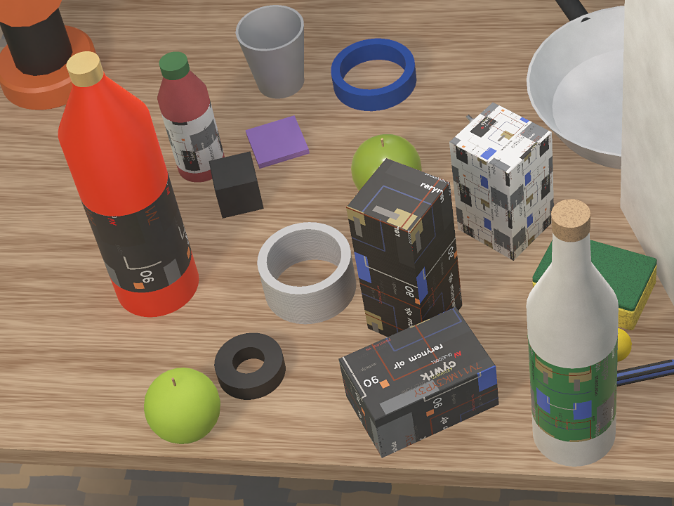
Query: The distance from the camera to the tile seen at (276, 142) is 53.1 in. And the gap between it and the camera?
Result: 53.1 in.
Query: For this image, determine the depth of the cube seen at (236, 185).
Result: The camera is 50.3 in from the cube seen at (236, 185).
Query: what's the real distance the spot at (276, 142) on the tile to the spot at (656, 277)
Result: It comes to 14.3 in.
